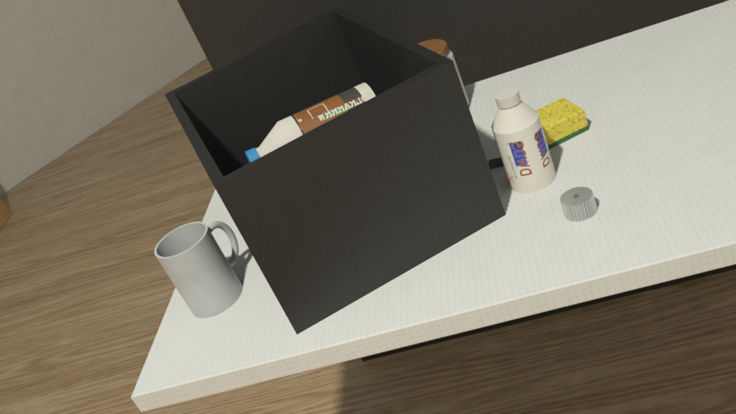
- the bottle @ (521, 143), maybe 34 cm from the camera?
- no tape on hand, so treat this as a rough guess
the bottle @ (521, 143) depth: 98 cm
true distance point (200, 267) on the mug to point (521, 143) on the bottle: 44 cm
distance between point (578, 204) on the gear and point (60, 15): 384 cm
